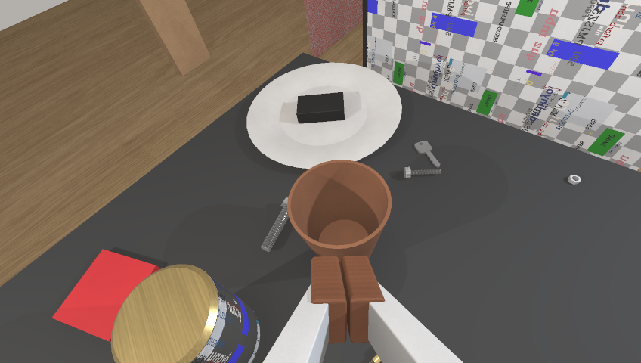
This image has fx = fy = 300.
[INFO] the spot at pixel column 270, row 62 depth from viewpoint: 2.116 metres
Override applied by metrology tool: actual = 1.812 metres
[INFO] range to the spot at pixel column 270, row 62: 1.812 metres
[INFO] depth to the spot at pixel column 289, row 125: 0.385 metres
